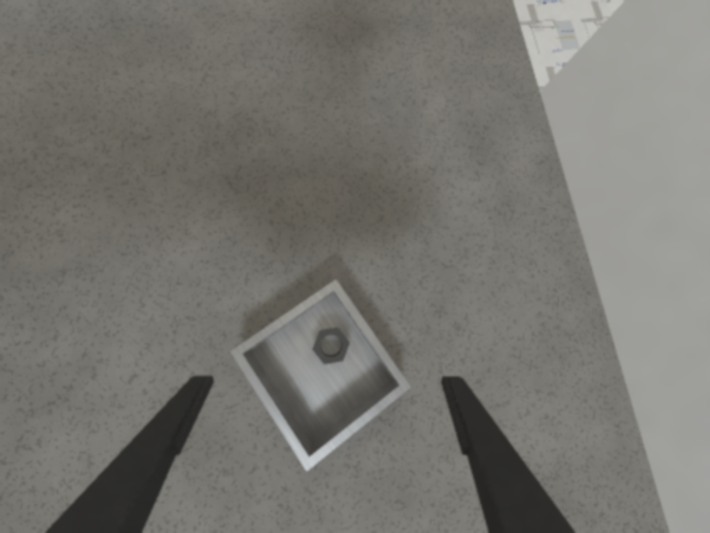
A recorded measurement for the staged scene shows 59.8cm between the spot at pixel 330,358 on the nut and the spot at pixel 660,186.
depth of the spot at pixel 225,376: 26.3cm
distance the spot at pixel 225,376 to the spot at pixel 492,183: 32.6cm
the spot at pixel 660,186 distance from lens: 48.4cm
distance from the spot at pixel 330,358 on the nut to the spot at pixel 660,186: 59.8cm
